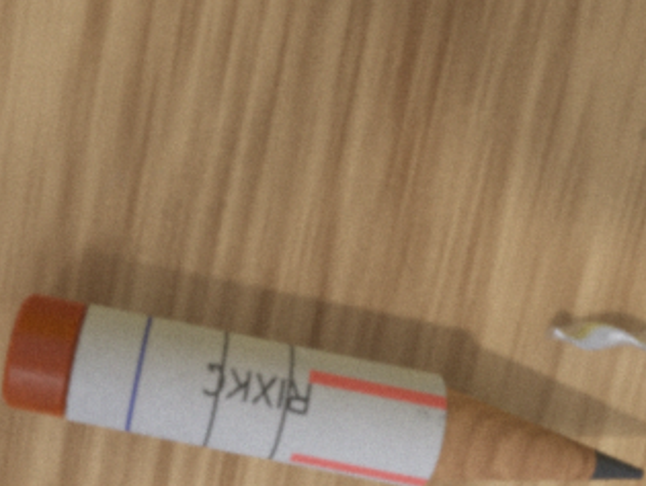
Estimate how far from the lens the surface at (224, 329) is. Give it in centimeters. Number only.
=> 16
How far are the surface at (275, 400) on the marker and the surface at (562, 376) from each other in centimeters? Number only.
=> 5
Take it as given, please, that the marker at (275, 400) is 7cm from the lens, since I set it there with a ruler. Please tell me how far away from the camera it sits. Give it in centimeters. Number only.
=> 7
